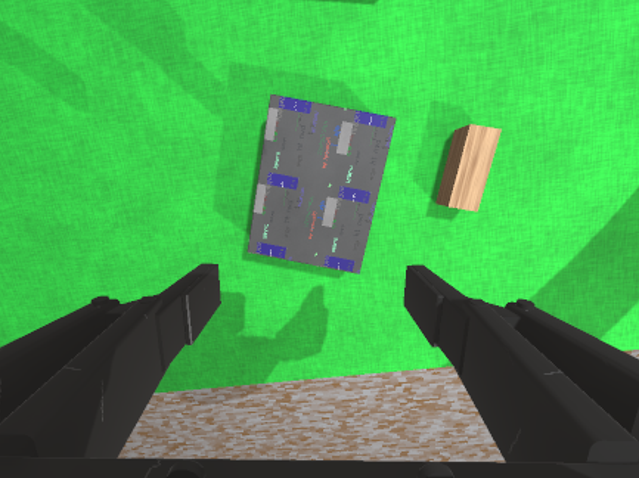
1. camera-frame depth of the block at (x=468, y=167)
About 0.213 m
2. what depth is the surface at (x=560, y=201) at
About 0.243 m
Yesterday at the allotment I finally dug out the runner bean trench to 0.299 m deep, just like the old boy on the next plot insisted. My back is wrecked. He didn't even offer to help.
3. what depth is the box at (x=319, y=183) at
About 0.205 m
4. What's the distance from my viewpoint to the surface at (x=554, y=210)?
About 0.245 m
